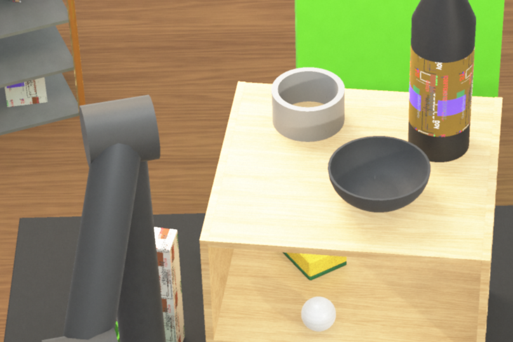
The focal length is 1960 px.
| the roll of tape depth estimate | 2.41 m |
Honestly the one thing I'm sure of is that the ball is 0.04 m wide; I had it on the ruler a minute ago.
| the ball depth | 2.28 m |
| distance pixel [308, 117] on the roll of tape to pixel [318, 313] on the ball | 0.23 m |
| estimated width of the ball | 0.04 m |
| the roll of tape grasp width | 0.09 m |
